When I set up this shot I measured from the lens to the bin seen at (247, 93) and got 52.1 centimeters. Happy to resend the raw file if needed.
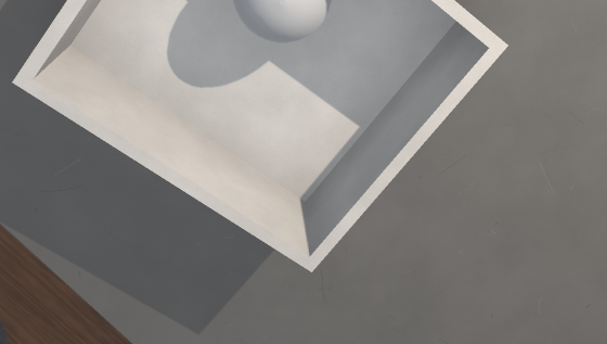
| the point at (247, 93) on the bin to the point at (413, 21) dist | 12.9 centimeters |
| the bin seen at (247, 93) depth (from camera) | 52.1 centimeters |
